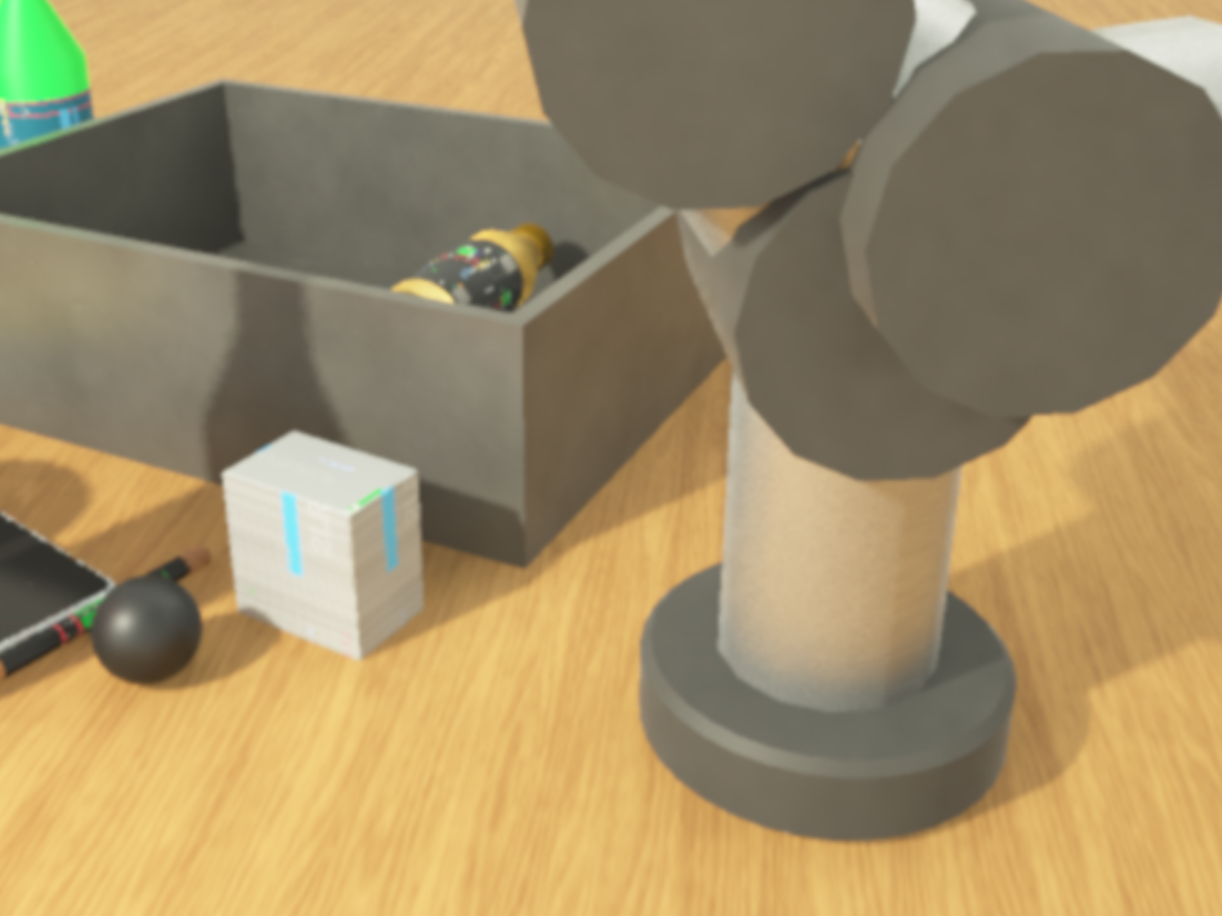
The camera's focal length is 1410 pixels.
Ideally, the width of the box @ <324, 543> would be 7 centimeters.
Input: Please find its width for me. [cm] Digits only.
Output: 7.8
